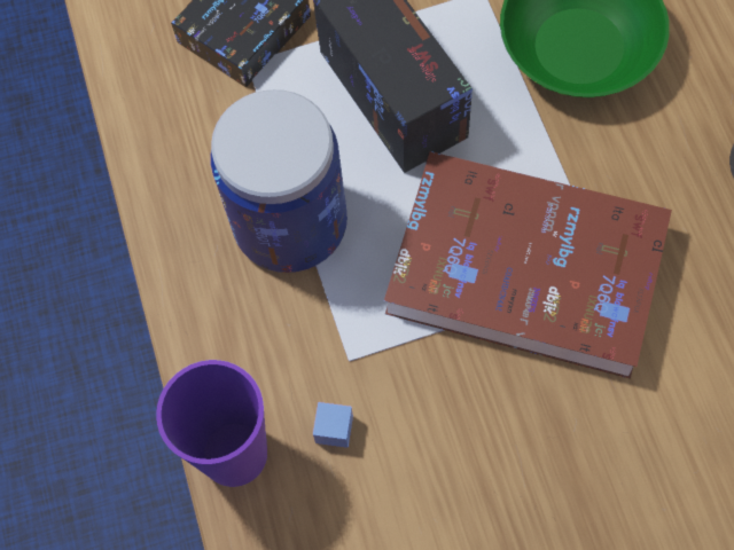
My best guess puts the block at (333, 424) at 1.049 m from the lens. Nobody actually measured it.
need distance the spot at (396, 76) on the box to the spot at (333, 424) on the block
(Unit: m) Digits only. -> 0.259
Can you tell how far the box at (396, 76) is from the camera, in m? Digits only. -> 0.903
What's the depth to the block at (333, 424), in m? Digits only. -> 0.862
